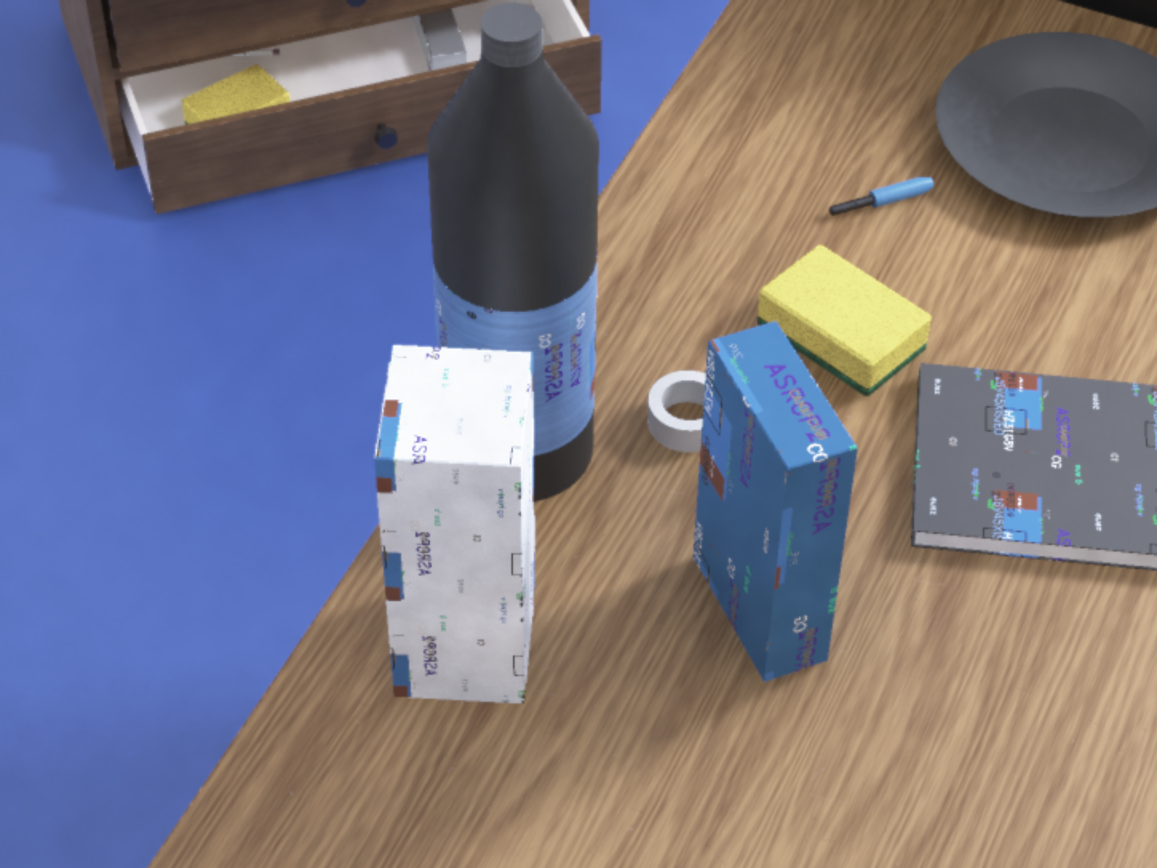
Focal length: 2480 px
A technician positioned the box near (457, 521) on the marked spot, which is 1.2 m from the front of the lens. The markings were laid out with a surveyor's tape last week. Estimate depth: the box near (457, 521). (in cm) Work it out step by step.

Depth = 120.0 cm (given)
Answer: 120.0 cm
